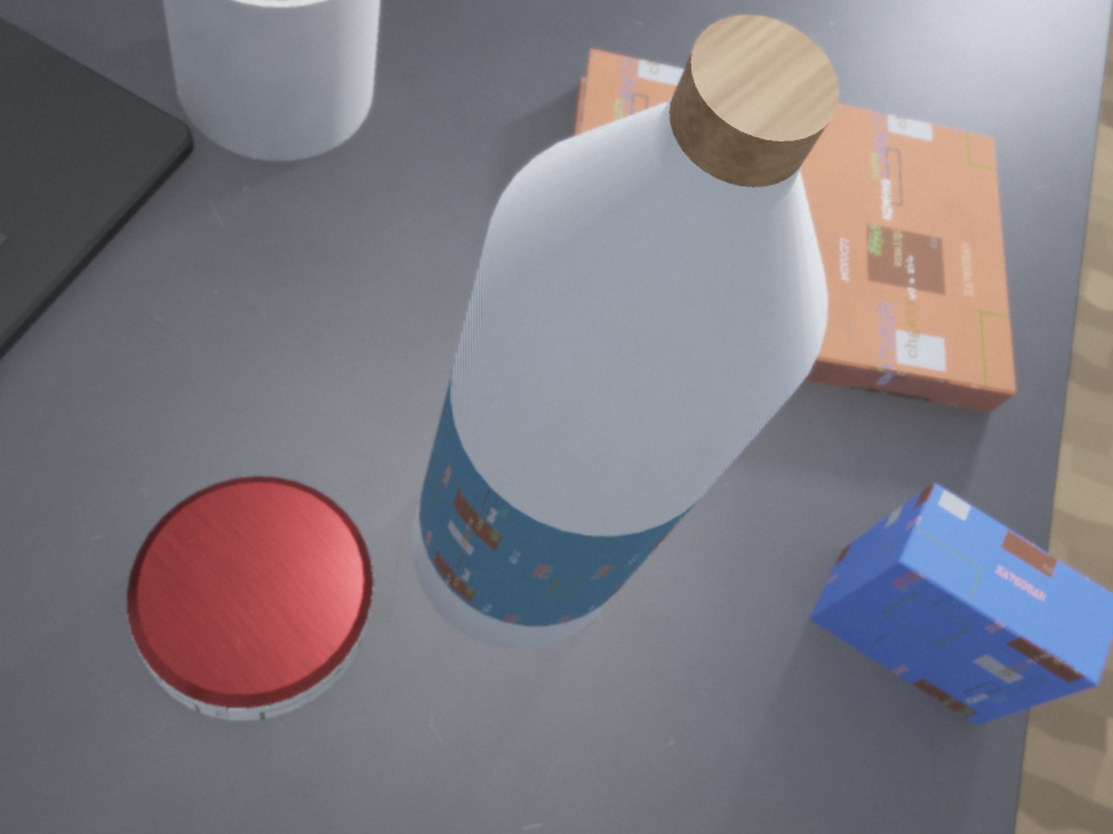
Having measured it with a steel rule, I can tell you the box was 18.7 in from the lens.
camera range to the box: 18.7 in
